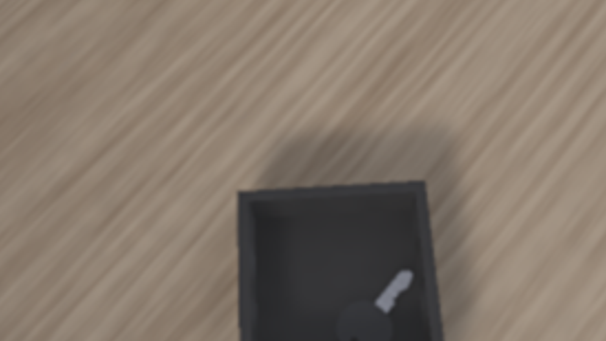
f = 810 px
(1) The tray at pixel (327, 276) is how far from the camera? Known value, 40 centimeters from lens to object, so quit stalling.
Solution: 40 centimeters
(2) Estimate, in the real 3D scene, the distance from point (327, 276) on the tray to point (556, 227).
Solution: 11.6 centimeters
